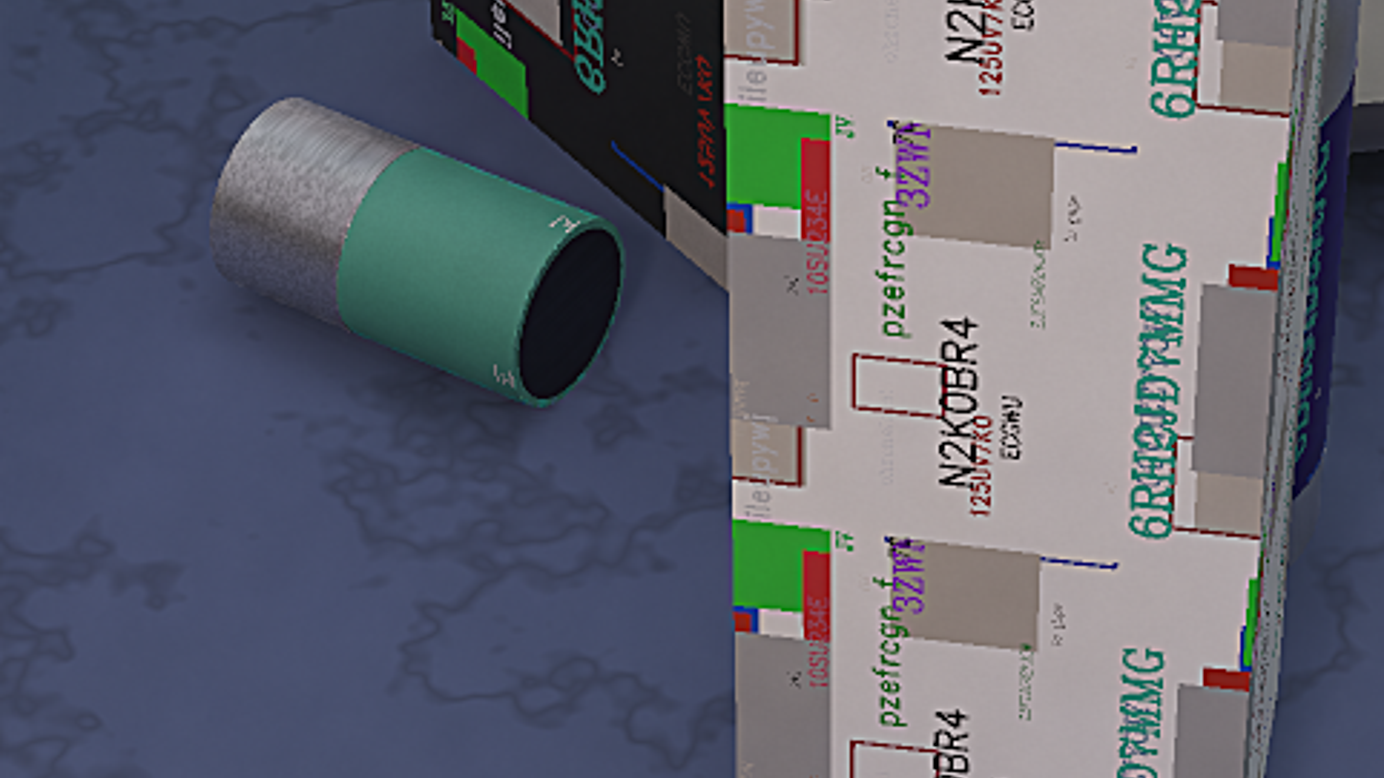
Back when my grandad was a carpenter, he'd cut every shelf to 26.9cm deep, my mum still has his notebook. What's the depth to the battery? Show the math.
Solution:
Real size ≈ 6.9 cm
Edge pixels: (221, 174), (610, 330)
Size in pixels = √((610 - 221)² + (330 - 174)²) = 419 px
Focal length ≈ 5410 px
Distance from the camera = focal length × real size / size in pixels = 5410 × 6.9 / 419 = 89.1 cm
